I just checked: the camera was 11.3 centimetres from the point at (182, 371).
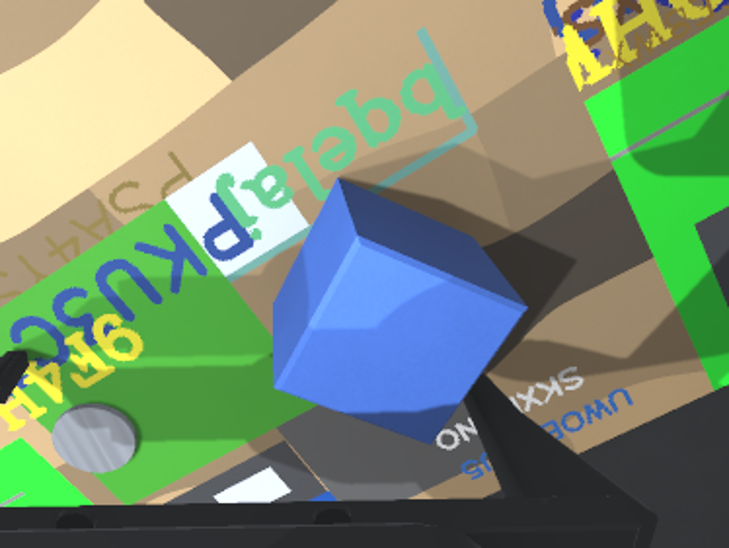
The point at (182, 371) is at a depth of 11.3 centimetres.
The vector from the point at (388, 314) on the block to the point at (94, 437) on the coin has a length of 6.9 centimetres.
